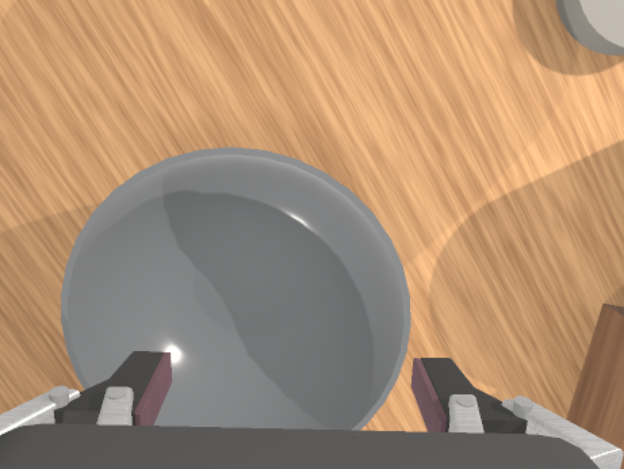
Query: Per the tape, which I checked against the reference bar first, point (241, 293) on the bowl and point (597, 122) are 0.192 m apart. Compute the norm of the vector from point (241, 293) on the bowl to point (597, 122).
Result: 0.192 m
